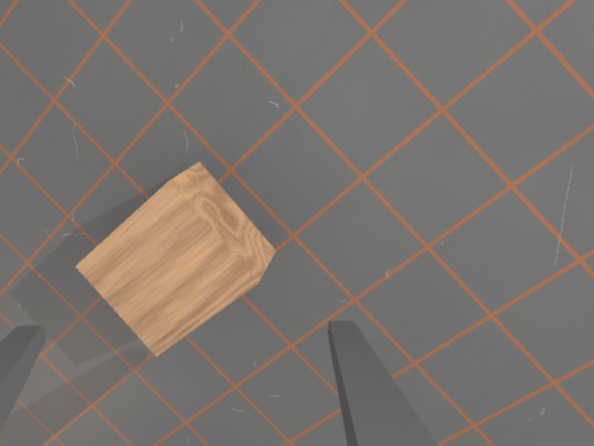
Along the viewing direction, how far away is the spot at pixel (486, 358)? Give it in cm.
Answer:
16.1 cm from the camera.
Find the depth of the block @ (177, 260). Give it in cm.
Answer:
Estimated at 14.1 cm.
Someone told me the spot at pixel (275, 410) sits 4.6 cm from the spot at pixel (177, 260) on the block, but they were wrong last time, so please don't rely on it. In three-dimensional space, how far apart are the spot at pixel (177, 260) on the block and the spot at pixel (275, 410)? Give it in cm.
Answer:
Approximately 7.3 cm.
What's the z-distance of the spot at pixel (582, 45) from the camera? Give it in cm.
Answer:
About 12.9 cm.
